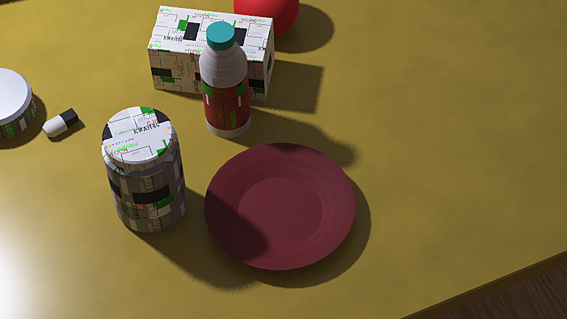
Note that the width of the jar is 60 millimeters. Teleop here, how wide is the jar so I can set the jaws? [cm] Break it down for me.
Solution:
Real size = 6.0 cm (from the question)
There's nothing to calculate: the width is 6.0 cm.
